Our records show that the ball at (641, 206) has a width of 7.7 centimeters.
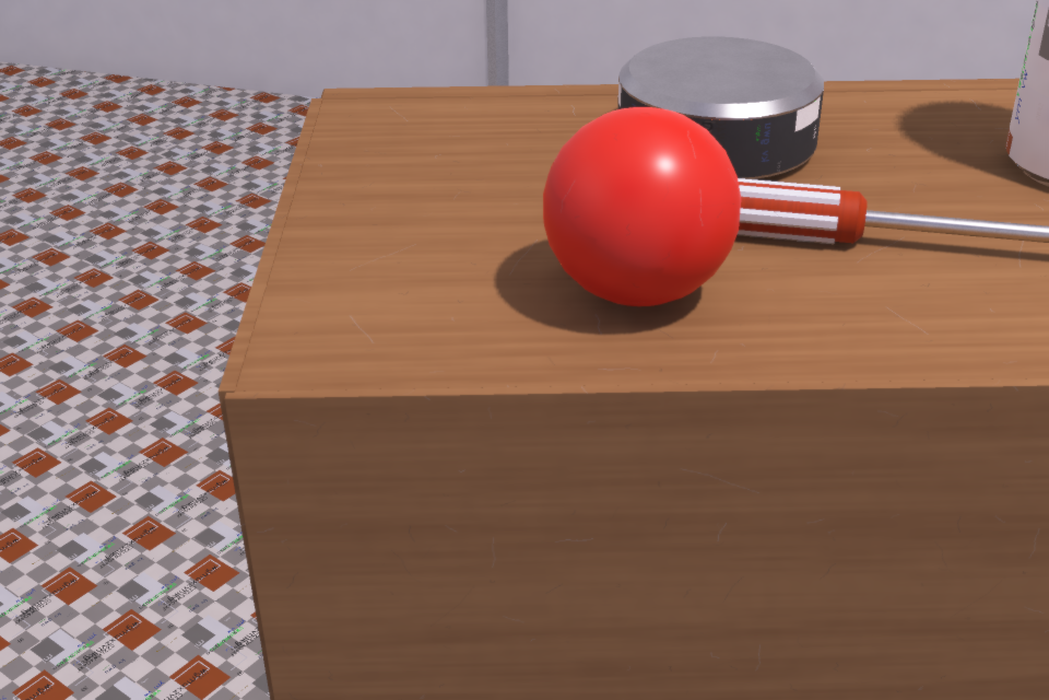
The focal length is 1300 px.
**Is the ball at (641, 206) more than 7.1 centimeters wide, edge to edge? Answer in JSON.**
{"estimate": true}

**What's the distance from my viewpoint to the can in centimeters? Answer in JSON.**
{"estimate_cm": 61.7}

